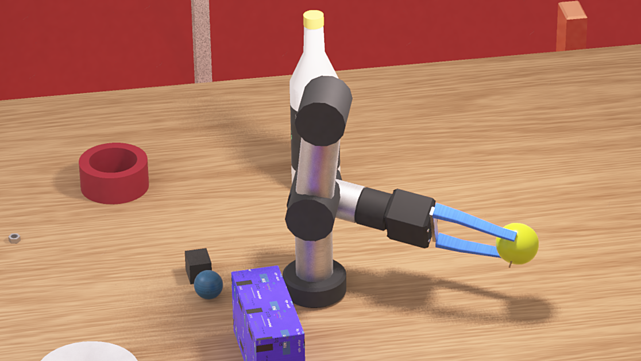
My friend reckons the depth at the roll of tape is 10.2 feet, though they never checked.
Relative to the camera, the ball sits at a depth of 11.6 feet.
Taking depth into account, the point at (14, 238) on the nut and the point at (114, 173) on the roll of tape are 0.6 feet apart.
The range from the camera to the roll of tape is 12.4 feet.
